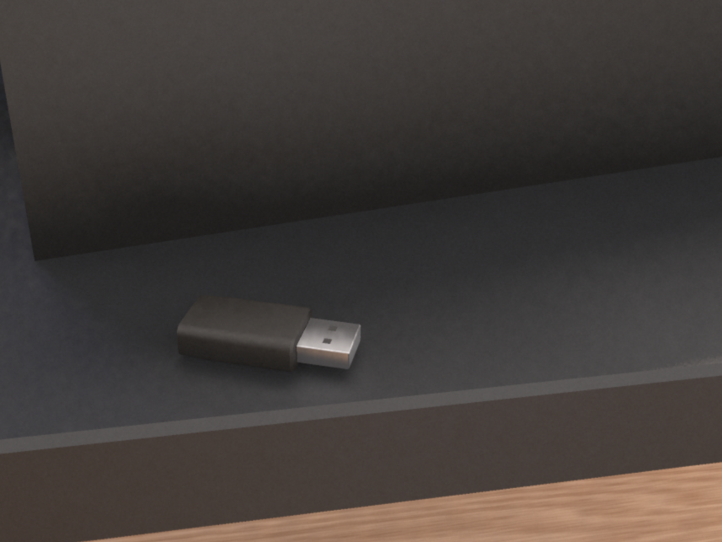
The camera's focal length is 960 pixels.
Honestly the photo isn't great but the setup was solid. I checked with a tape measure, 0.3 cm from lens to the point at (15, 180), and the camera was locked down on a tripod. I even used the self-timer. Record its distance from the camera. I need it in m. About 0.299 m, going by the photo. Is 0.3 cm a typo?
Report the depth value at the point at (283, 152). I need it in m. 0.265 m
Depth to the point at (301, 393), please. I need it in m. 0.205 m
